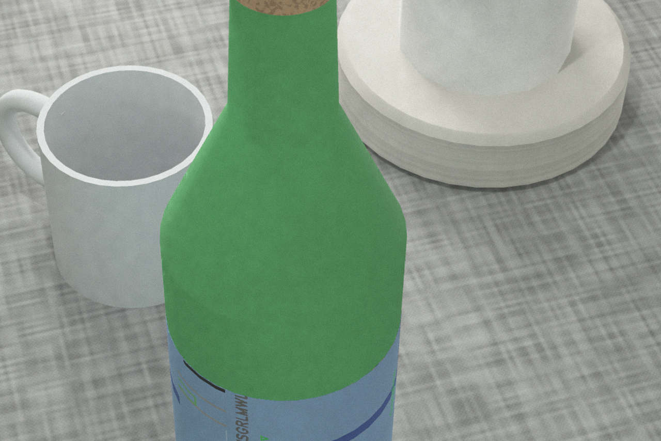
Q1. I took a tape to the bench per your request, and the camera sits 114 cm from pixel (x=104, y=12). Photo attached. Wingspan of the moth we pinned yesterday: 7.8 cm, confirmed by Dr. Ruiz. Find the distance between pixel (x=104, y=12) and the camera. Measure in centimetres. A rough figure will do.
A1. 114

